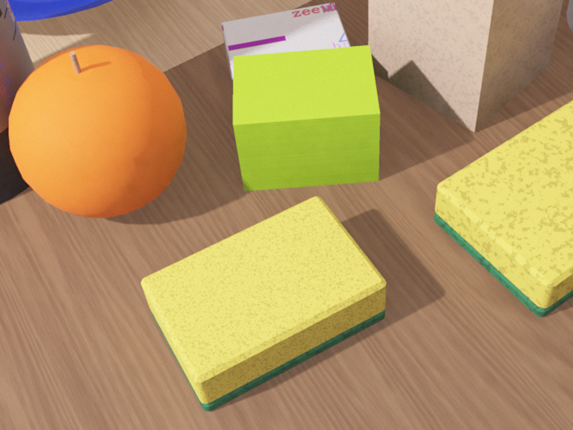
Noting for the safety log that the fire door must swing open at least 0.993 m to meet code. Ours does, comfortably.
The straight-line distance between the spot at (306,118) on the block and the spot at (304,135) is 0.011 m.
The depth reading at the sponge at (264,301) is 0.341 m.
